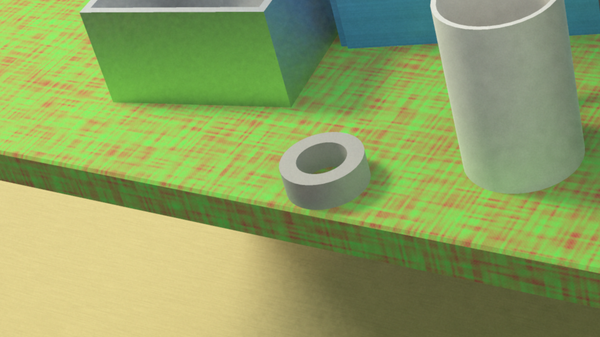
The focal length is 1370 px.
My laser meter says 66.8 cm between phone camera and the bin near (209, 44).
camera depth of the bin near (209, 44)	66.8 cm
